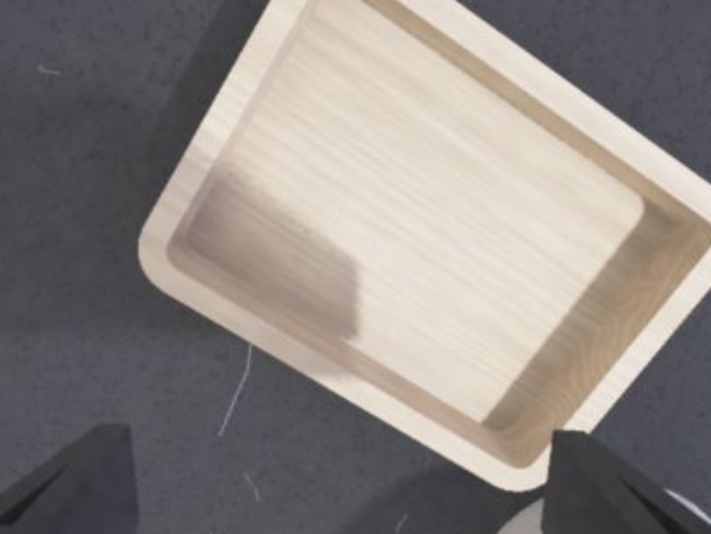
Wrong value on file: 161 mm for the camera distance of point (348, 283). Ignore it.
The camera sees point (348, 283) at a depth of 143 mm.
